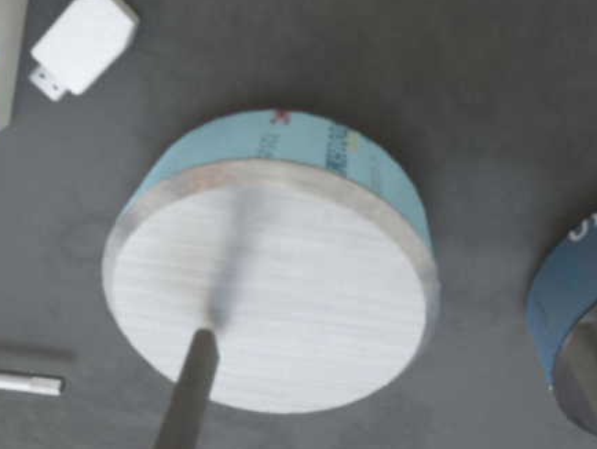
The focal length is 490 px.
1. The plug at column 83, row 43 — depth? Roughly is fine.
5 inches
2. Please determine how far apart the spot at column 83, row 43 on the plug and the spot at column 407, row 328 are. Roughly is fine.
4 inches
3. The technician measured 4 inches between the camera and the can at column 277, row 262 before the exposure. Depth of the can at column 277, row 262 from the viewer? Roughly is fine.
4 inches
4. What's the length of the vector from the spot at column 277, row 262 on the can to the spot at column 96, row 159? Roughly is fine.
2 inches
